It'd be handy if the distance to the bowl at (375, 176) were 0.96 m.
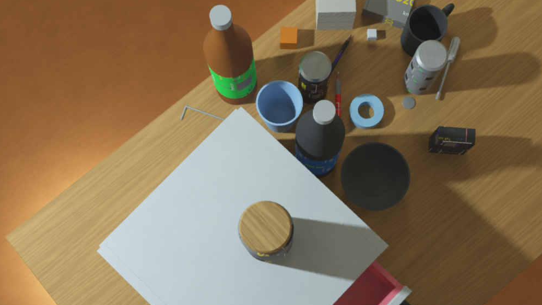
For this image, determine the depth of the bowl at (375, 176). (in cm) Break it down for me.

Actual size ~ 12.1 cm
Edges: (340, 176), (410, 176)
Size in the image = 410 - 340 = 70 px
Focal length ~ 680 px
Distance = focal length * actual size / size in the image = 680 * 12.1 / 70 = 117.5 cm
